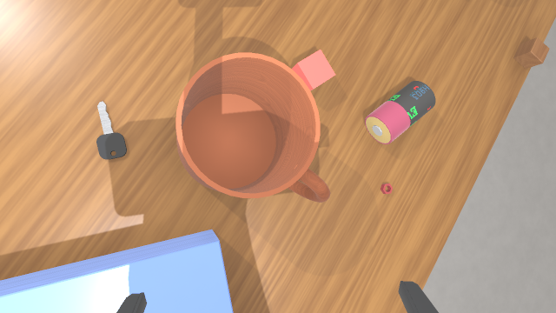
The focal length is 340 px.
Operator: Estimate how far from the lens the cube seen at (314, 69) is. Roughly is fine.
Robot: approximately 0.29 m
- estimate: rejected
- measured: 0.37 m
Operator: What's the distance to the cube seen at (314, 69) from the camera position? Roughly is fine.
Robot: 0.37 m
